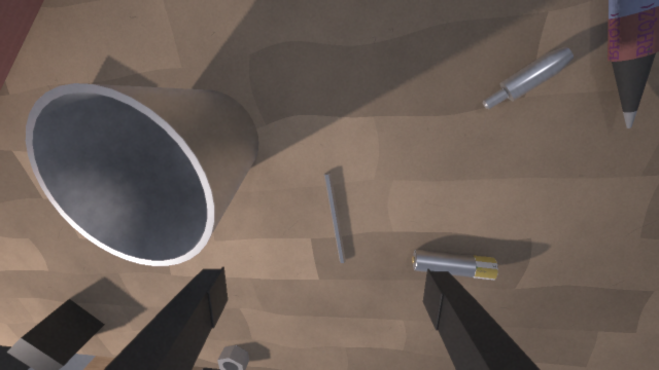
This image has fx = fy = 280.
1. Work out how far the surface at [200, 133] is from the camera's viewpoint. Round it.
Looks like 11 centimeters.
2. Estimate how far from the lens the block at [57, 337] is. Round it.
Around 28 centimeters.
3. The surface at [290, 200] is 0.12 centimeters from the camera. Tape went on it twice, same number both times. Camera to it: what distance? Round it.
Roughly 20 centimeters. The 0.12 centimeters figure must have the wrong number or unit.
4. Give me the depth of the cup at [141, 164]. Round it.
16 centimeters, roughly.
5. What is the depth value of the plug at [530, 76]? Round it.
Looks like 13 centimeters.
